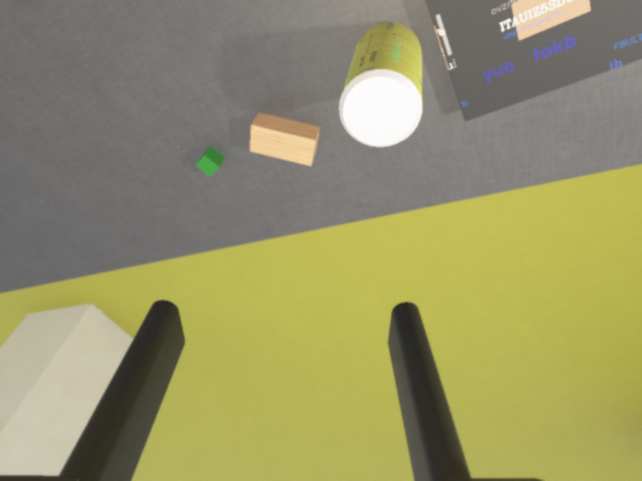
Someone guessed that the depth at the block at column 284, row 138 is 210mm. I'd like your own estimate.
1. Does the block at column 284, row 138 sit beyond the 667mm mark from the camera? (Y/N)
N.
